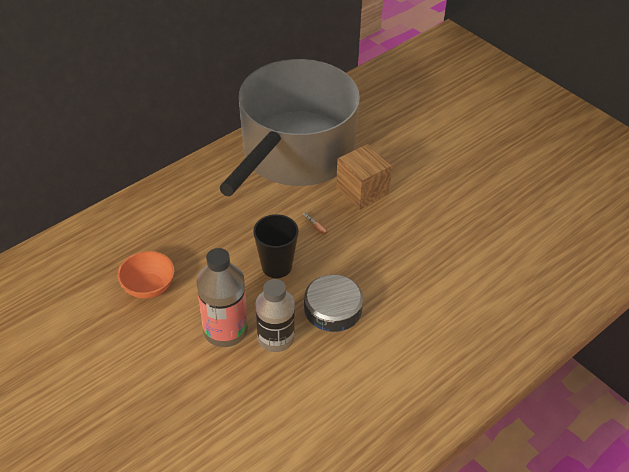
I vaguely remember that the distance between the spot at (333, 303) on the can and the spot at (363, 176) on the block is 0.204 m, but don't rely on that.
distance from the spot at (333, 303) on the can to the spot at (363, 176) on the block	0.236 m
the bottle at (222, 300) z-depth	1.124 m
